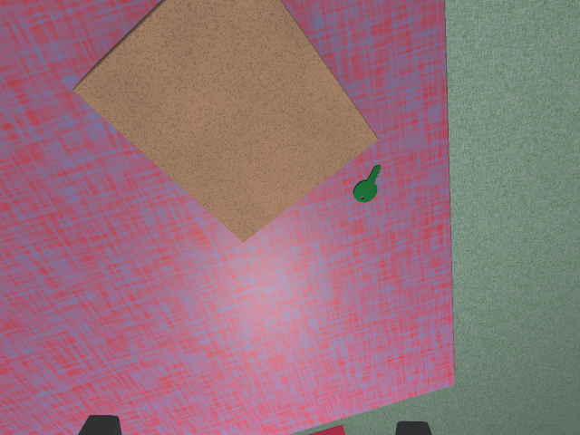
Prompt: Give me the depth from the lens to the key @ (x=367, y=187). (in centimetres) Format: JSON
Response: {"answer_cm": 45.4}

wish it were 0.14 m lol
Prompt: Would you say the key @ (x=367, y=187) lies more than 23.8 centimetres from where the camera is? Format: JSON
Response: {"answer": true}

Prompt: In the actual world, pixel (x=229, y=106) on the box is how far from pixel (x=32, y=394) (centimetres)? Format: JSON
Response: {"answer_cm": 46.6}

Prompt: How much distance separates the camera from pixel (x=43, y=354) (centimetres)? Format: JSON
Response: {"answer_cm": 50.5}

